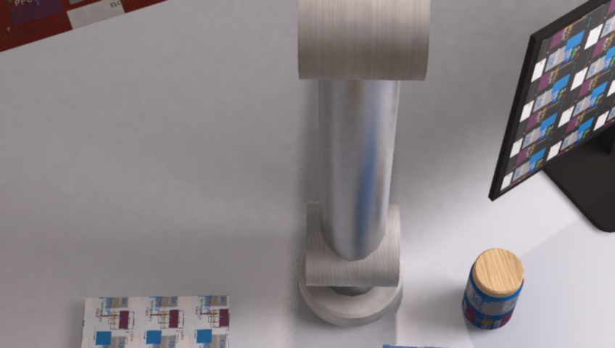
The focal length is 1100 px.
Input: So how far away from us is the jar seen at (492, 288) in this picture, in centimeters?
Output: Around 126.6 centimeters
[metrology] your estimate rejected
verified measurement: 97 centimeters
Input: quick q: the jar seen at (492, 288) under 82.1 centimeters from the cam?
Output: No
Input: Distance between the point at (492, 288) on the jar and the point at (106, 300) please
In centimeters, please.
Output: Around 36.4 centimeters
